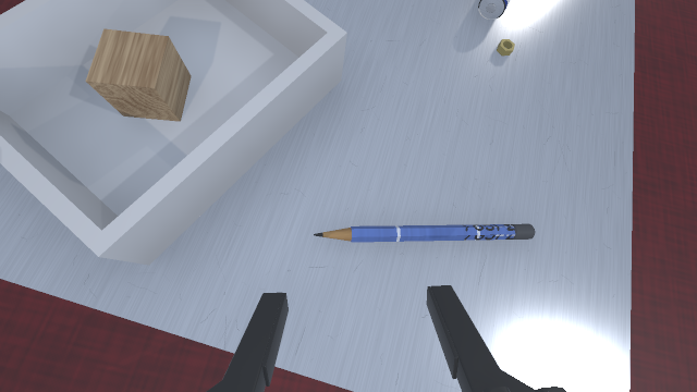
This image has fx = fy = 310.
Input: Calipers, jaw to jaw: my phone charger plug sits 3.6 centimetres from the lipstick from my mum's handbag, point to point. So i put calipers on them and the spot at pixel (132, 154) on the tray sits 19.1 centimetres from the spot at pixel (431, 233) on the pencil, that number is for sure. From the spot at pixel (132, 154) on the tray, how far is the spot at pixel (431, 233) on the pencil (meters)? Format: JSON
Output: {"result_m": 0.191}
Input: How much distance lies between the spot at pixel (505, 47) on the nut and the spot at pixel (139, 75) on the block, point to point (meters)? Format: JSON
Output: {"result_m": 0.261}
